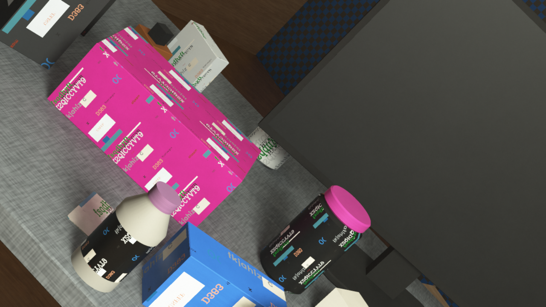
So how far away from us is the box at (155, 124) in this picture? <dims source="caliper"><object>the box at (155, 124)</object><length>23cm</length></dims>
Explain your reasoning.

True size = 23.0 cm (as stated)
Endpoints: (83, 57), (228, 194)
Size in the image = √((228 − 83)² + (194 − 57)²) = 199 px
Focal length ≈ 1080 px
Depth = focal length × true size / size in the image = 1080 × 23.0 / 199 = 124.8 cm
